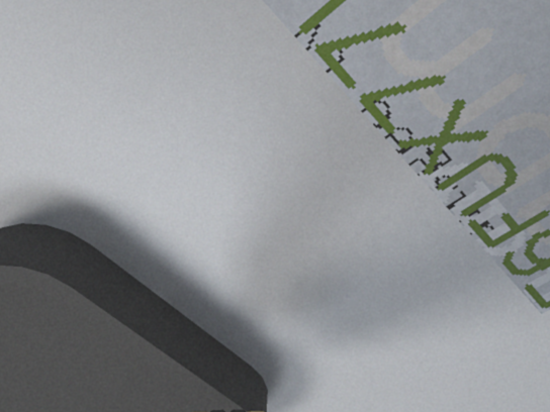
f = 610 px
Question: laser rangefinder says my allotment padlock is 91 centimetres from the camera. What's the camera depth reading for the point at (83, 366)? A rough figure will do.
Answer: 11 centimetres

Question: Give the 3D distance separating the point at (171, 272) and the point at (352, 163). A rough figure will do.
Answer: 4 centimetres

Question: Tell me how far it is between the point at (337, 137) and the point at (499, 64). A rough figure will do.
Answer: 3 centimetres

